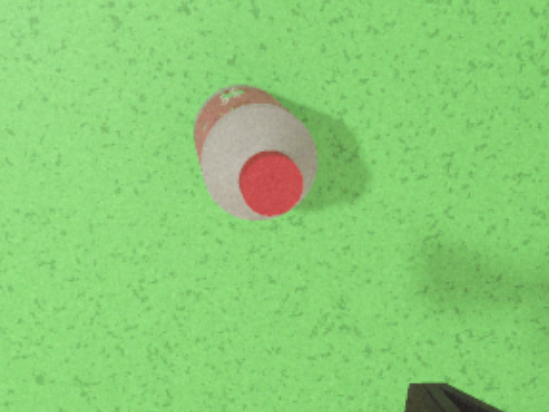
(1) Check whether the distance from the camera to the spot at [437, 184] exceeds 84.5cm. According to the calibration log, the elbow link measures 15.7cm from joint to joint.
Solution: No
